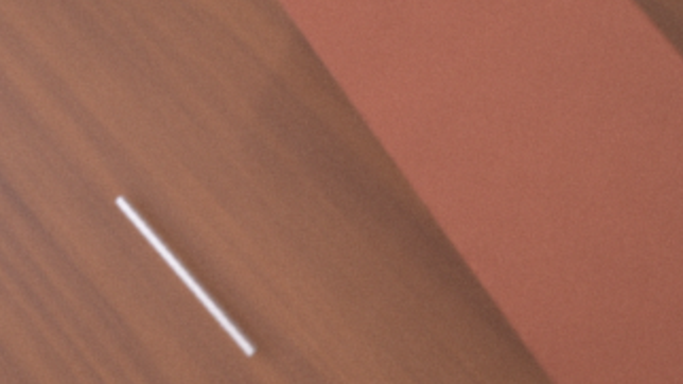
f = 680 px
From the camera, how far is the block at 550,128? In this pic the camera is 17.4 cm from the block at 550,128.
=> 17.4 cm.
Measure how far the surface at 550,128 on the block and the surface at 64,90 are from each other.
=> 20.2 cm.
